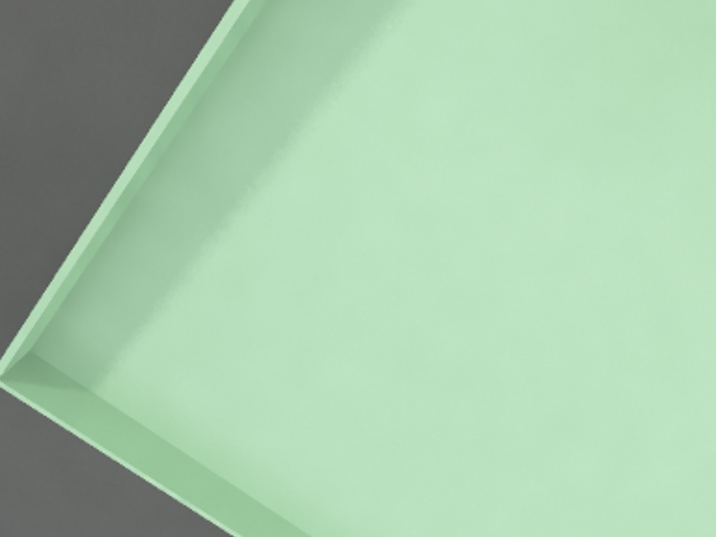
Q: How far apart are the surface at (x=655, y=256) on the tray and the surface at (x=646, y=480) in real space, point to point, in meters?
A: 0.079 m
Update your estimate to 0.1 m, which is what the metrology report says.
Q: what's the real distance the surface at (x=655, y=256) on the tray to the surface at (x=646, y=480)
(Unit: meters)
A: 0.1 m
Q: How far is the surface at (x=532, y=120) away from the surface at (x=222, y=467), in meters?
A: 0.212 m
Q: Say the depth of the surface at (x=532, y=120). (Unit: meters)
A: 0.217 m
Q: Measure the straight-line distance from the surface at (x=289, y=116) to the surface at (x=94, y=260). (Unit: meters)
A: 0.104 m
